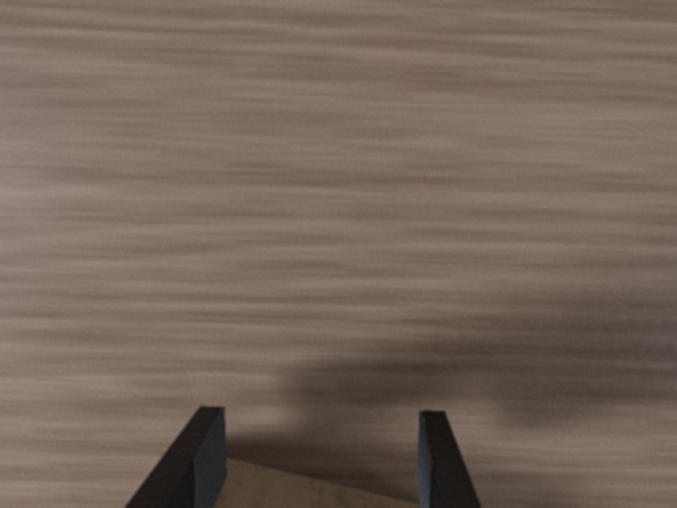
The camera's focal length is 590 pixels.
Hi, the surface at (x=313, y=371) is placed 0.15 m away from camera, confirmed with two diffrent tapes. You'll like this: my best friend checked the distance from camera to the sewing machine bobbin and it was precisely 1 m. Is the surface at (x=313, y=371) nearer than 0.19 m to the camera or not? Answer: Yes
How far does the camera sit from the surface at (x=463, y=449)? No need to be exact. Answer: About 0.16 m
